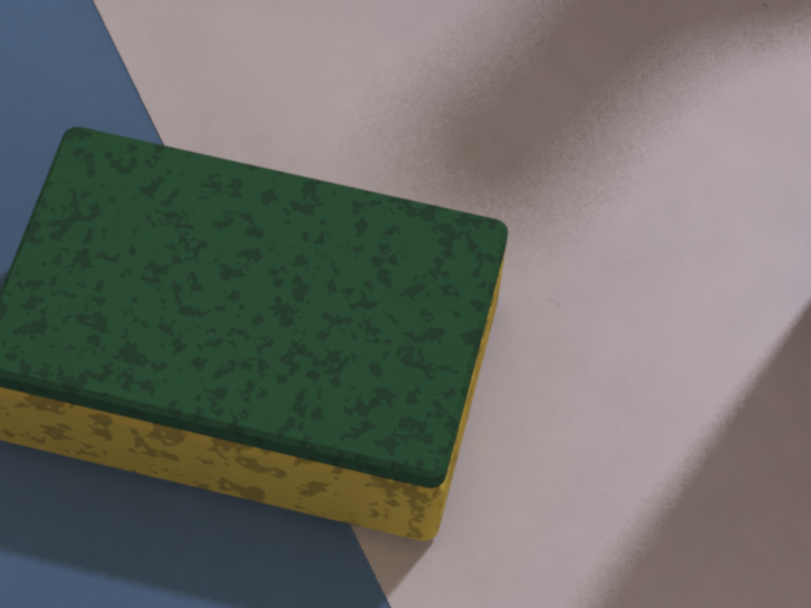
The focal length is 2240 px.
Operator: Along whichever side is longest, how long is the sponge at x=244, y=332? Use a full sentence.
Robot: The span of the sponge at x=244, y=332 along its longest direction is 8.9 cm.
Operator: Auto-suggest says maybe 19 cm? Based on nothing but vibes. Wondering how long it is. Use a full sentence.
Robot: The span of the sponge at x=244, y=332 along its longest direction is 8.9 cm.
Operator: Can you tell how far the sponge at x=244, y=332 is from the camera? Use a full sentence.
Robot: Relative to the camera, the sponge at x=244, y=332 sits at a depth of 41 cm.
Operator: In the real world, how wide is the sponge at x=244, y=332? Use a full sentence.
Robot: For the sponge at x=244, y=332, the width is 6.2 cm.
